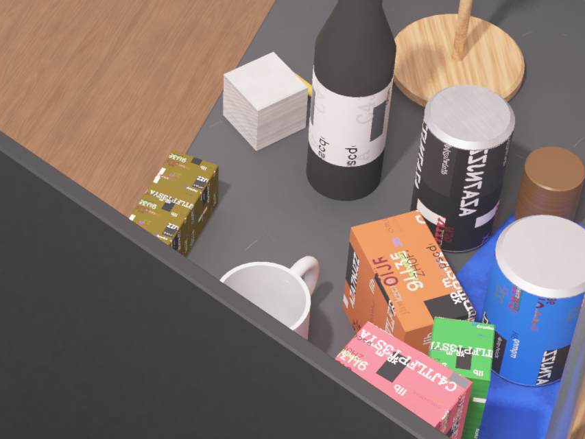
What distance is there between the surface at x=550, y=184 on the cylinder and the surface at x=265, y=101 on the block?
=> Approximately 23.3cm.
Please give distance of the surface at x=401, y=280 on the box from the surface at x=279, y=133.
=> Approximately 24.5cm.
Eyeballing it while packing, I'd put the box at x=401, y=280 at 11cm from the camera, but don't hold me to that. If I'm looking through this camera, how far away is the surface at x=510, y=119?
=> Approximately 122.1cm.
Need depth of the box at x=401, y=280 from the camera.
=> Approximately 115.7cm.
